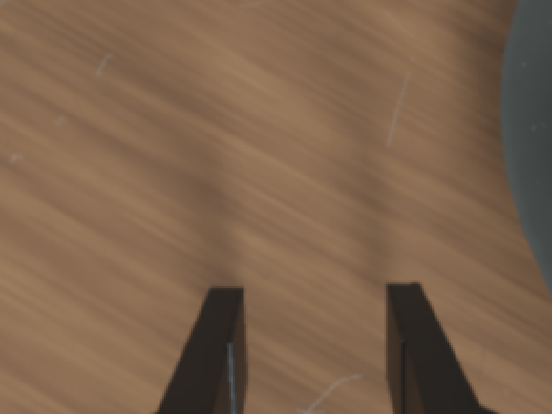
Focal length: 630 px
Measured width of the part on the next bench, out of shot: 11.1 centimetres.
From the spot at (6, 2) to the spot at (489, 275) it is 14.2 centimetres.
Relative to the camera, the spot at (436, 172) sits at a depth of 16.4 centimetres.
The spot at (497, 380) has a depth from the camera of 16.1 centimetres.
